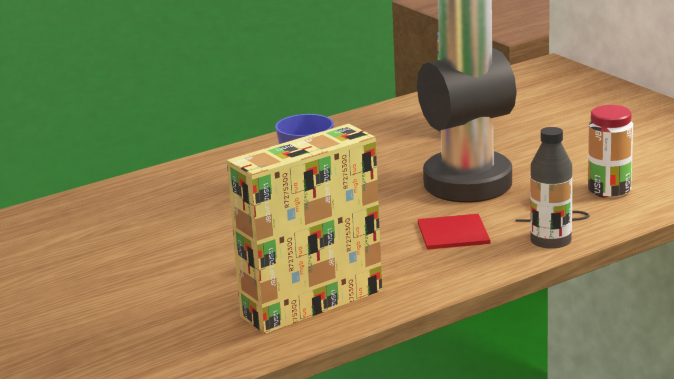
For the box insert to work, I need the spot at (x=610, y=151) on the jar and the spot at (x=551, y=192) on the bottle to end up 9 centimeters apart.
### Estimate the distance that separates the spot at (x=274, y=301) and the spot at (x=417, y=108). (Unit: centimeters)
approx. 79 centimeters

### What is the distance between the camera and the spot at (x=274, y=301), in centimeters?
approx. 193 centimeters

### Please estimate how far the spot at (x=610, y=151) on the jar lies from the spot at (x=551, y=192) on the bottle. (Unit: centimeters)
approx. 18 centimeters

